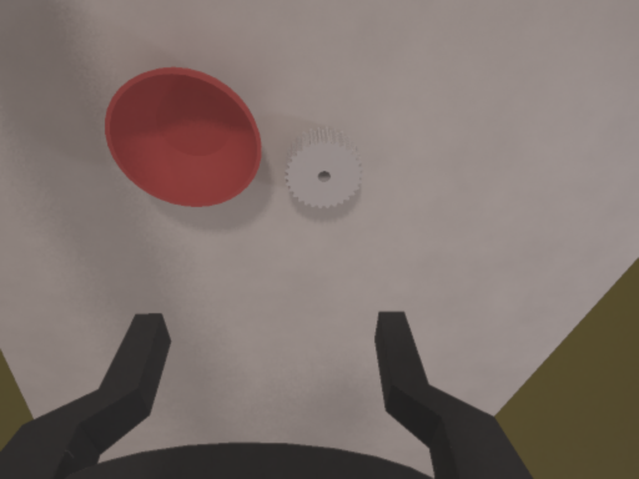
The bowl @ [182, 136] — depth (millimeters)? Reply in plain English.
Relative to the camera, the bowl @ [182, 136] sits at a depth of 299 mm.
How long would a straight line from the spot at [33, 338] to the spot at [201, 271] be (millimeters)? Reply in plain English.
The straight-line distance between the spot at [33, 338] and the spot at [201, 271] is 206 mm.
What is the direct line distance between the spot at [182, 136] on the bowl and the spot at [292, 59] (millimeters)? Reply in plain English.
The 3D distance between the spot at [182, 136] on the bowl and the spot at [292, 59] comes to 93 mm.
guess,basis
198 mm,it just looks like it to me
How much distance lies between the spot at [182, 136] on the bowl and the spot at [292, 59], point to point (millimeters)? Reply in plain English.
The 3D distance between the spot at [182, 136] on the bowl and the spot at [292, 59] comes to 93 mm.
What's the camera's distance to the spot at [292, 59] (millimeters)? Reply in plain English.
Measured from the camera, the spot at [292, 59] is 273 mm away.
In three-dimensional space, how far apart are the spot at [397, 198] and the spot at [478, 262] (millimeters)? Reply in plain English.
The distance from the spot at [397, 198] to the spot at [478, 262] is 115 mm.
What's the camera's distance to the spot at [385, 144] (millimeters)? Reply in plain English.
The camera sees the spot at [385, 144] at a depth of 315 mm.
